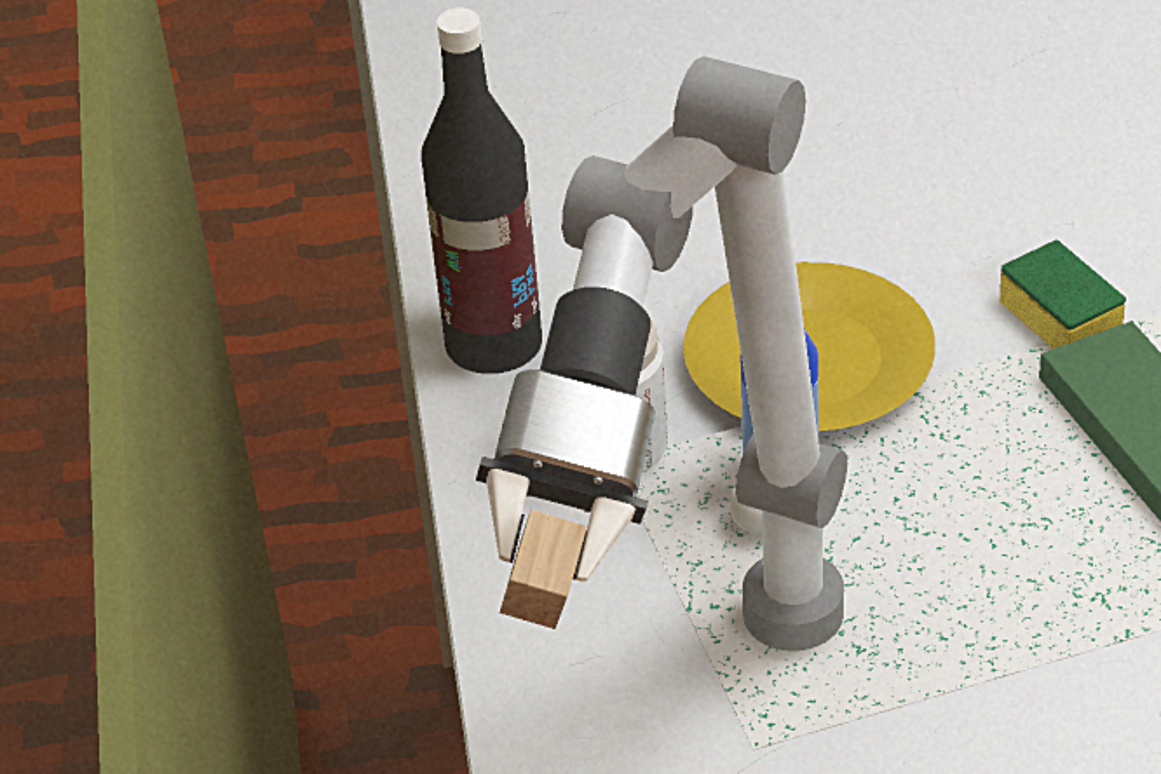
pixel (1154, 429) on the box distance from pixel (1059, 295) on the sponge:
0.15 m
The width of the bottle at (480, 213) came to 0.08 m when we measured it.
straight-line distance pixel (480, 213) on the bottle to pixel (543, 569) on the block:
0.68 m
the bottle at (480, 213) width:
0.08 m
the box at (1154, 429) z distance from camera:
2.29 m
